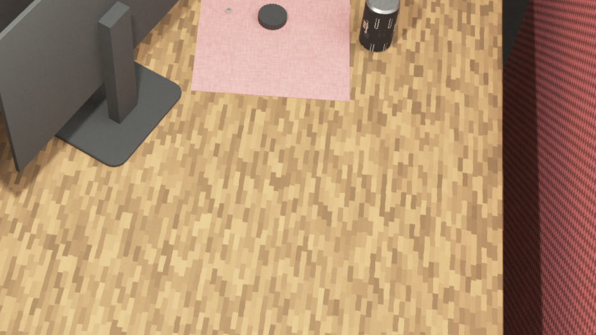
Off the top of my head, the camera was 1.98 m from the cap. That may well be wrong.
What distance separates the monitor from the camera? Around 1.76 m.
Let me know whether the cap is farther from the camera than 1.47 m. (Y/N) Y.
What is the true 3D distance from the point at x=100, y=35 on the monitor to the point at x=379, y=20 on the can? About 0.55 m, straight-line.
